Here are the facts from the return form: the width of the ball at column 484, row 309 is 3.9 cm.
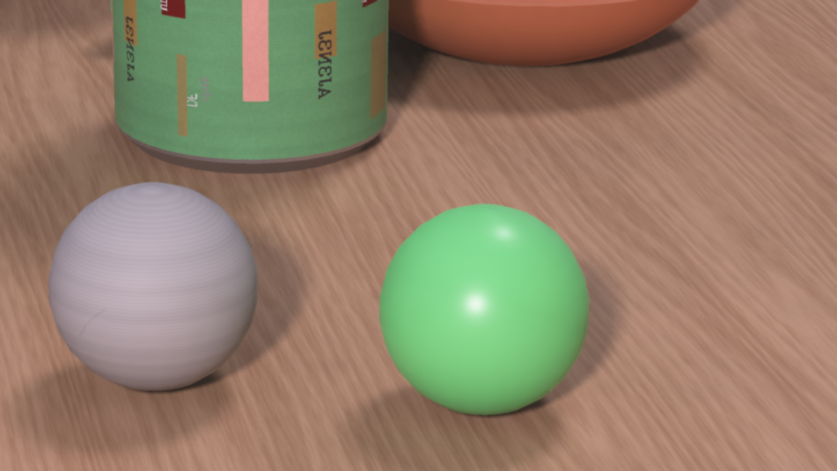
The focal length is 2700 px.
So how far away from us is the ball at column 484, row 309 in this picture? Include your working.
True span = 3.9 cm (as stated)
Endpoints: (410, 383), (558, 235)
Apparent span = √((558 − 410)² + (383 − 235)²) = 209 px
Depth = focal length × true span ÷ apparent span = 2700 × 3.9 ÷ 209 = 50.4 cm
